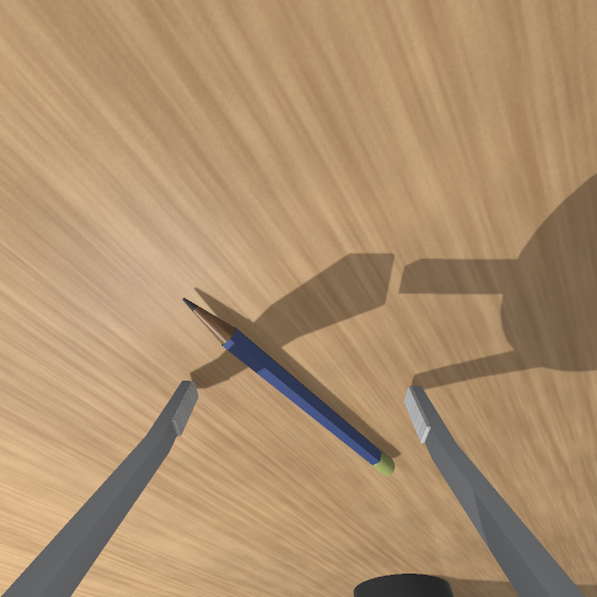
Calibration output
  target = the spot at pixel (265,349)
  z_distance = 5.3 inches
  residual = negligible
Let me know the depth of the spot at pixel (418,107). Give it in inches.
That's 3.3 inches.

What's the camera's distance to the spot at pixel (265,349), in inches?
No need to estimate: it's 5.3 inches.

